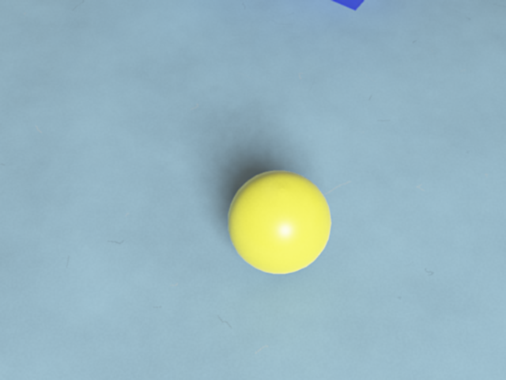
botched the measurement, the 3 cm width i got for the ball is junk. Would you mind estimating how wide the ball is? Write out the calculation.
Distance ≈ 26.8 cm
Endpoints: (228, 222), (330, 222)
Size in pixels = 330 - 228 = 102 px
Focal length ≈ 720 px
True size = distance * size in pixels / focal length = 26.8 * 102 / 720 = 3.8 cm
